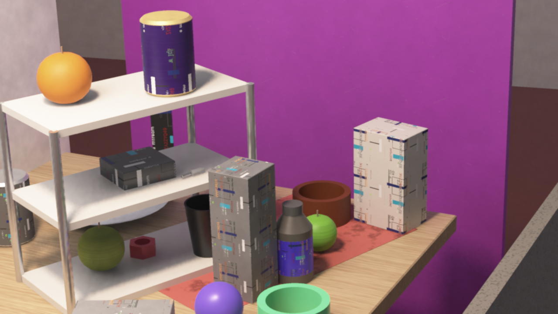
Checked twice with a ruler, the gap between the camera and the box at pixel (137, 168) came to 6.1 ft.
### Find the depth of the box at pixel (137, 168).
6.1 ft

